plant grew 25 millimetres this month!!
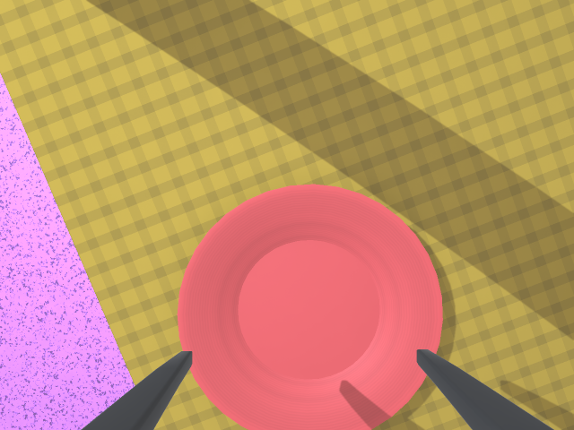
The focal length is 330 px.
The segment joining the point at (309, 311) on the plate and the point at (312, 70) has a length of 168 millimetres.
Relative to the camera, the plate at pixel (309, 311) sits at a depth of 235 millimetres.
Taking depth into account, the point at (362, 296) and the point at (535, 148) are 159 millimetres apart.
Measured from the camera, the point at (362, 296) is 235 millimetres away.
